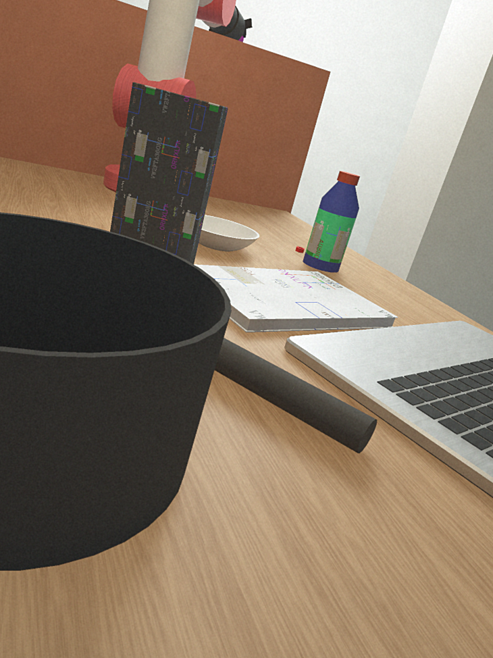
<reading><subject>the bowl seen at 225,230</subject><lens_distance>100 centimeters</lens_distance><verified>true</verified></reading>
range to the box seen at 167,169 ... 70.2 centimeters.
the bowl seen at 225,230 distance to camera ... 100 centimeters.
